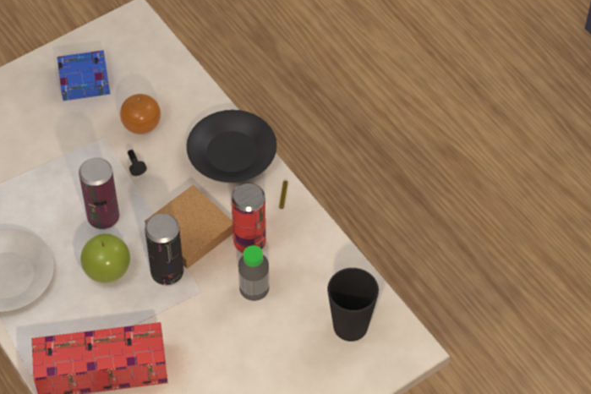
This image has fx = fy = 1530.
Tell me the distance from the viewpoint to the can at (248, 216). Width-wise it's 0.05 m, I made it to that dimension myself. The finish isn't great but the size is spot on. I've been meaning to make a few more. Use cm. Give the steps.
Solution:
Actual size = 5.0 cm (given)
Opposite edges: (233, 218), (265, 217)
Size in the image = √((265 − 233)² + (218 − 217)²) = 32 px
Depth = focal length × actual size / size in the image = 1530 × 5.0 / 32 = 239.1 cm
